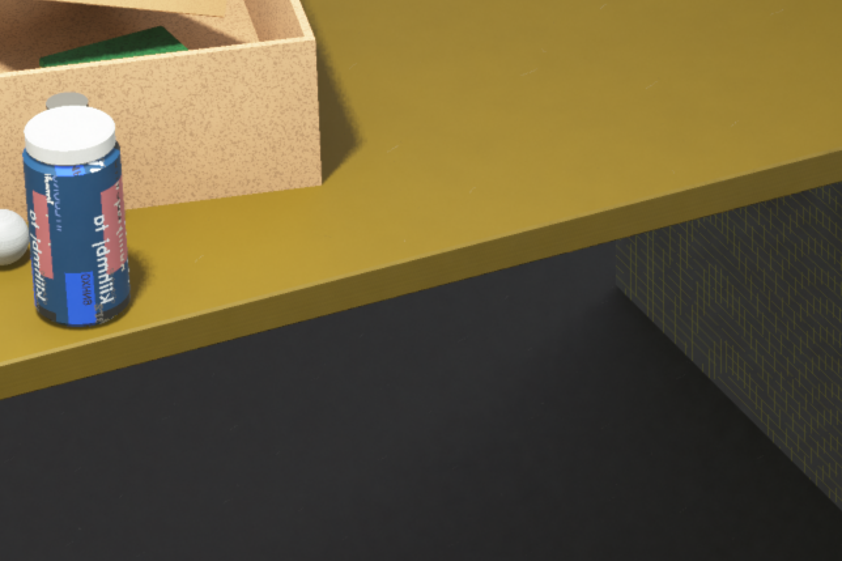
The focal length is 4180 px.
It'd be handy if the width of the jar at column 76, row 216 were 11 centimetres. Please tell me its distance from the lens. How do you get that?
Physical size ≈ 6.5 cm
Edge pixels: (27, 220), (123, 212)
Apparent size = √((123 - 27)² + (220 - 212)²) = 96 px
Depth = focal length · physical size / apparent size = 4180 · 6.5 / 96 = 283.0 cm
